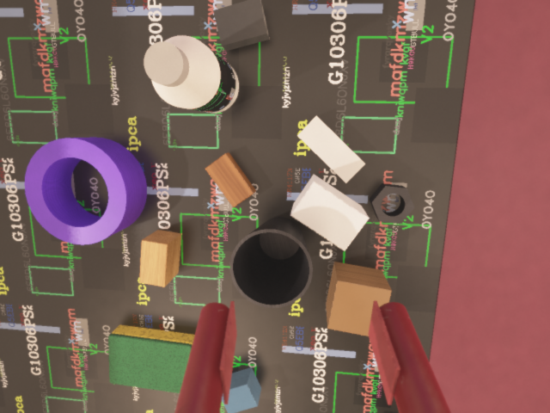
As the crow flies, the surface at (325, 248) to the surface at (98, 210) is 279 millimetres.
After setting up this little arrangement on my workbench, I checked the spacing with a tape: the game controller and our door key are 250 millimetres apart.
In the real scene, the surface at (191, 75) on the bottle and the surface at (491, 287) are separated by 1193 millimetres, point to point.
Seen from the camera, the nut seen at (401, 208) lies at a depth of 382 millimetres.
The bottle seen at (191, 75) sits 278 millimetres from the camera.
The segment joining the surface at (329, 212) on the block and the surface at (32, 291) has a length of 407 millimetres.
